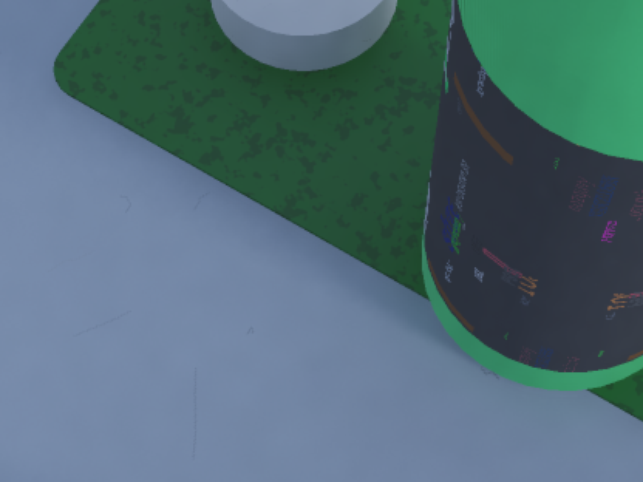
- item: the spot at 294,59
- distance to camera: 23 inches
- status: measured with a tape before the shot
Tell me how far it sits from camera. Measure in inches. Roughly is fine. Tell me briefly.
Based on your figure, 23 inches.

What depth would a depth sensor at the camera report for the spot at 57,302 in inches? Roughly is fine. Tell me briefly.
Depth: 22 inches.

